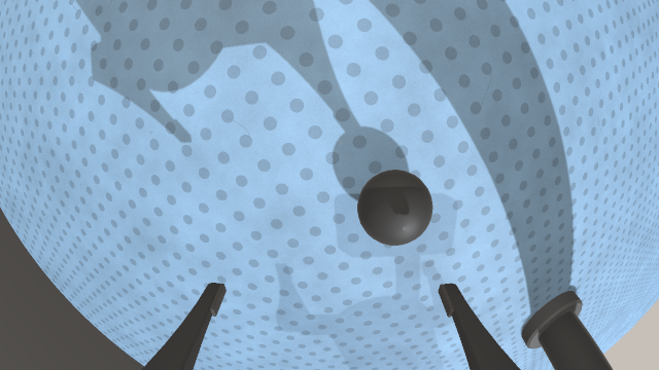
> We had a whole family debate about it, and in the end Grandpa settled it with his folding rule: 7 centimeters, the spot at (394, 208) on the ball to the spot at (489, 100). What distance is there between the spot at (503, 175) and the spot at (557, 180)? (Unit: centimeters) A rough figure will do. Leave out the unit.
5
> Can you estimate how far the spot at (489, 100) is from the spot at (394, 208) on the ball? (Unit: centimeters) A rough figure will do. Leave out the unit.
7
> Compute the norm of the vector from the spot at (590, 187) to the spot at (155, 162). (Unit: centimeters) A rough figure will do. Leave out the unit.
27
